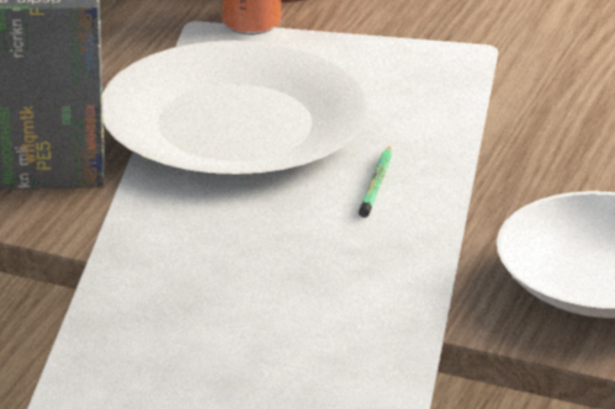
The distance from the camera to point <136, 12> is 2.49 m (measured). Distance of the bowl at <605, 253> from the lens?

2.14 m

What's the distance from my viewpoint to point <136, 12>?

2.49 m

